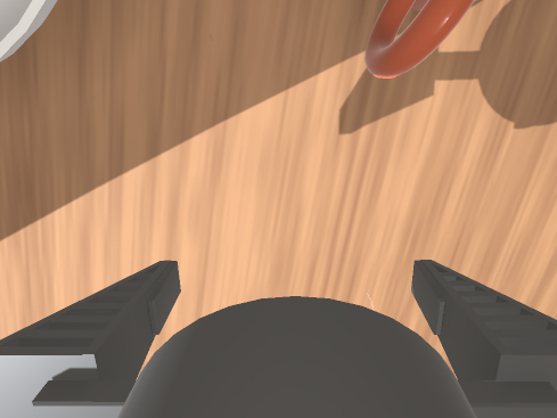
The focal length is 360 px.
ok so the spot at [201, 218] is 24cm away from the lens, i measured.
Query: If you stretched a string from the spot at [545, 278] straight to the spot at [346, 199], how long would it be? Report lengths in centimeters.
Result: Roughly 15.6cm
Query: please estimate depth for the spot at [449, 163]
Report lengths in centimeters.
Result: Roughly 22.5cm
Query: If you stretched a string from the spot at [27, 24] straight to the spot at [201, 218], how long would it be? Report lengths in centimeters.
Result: Roughly 13.6cm
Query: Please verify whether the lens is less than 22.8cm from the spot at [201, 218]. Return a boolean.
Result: False
